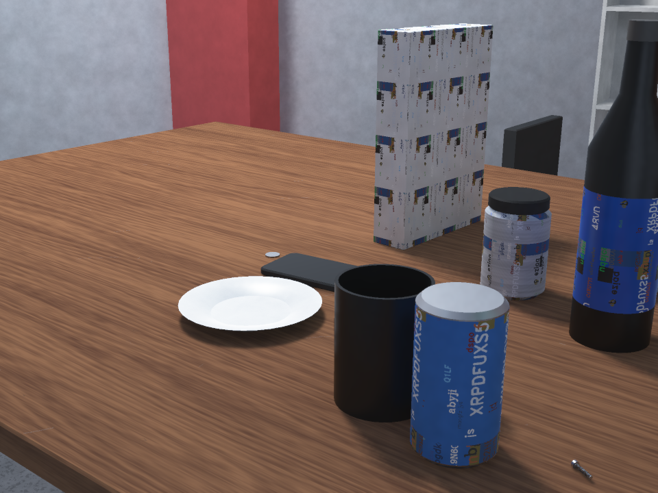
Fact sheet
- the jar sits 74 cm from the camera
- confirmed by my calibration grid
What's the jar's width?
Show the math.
Depth ≈ 74.0 cm (from the question)
Opposite edges: (483, 240), (548, 246)
Apparent size = sqrt((548 - 483)^2 + (246 - 240)^2) = 65 px
Focal length ≈ 830 px
Physical size = depth * apparent size / focal length = 74.0 * 65 / 830 = 5.8 cm
